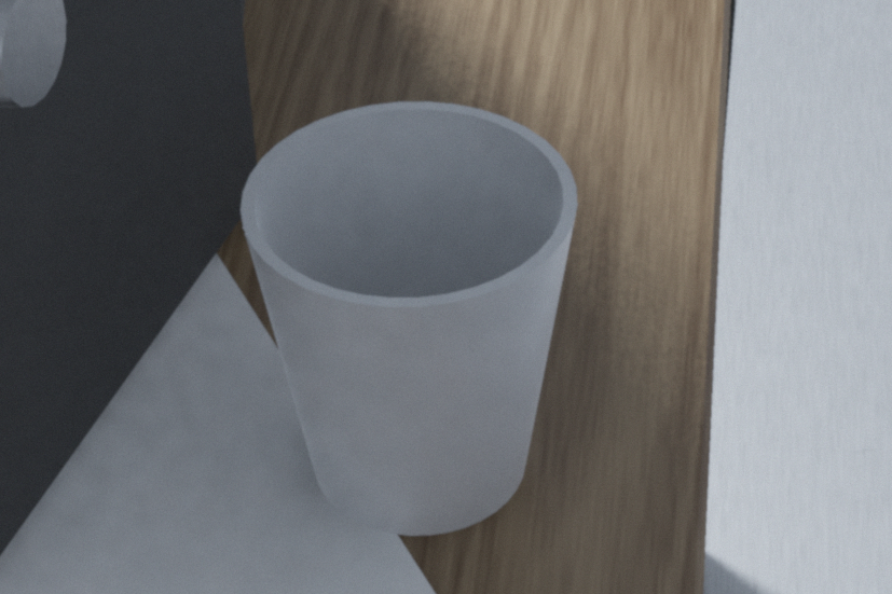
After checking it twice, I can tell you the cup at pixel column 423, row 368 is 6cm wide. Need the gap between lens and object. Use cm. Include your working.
Real size = 6.0 cm (as stated)
Endpoints: (260, 286), (549, 344)
Size in pixels = √((549 − 260)² + (344 − 286)²) = 295 px
Focal length ≈ 2140 px
Depth = focal length × real size ÷ size in pixels = 2140 × 6.0 ÷ 295 = 43.5 cm
